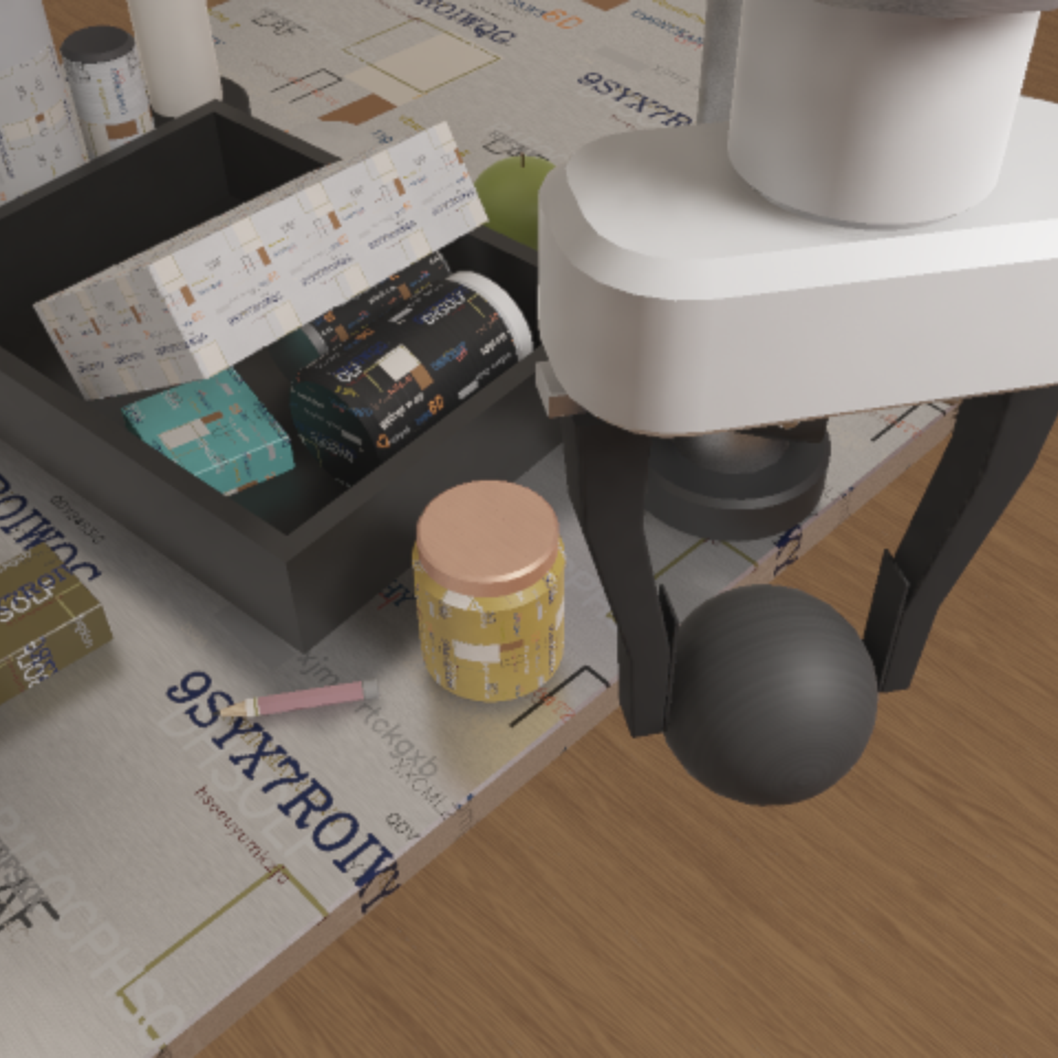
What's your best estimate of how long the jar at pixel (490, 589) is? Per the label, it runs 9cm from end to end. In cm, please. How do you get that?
True span = 9.0 cm (your figure)
So the length is 9.0 cm.
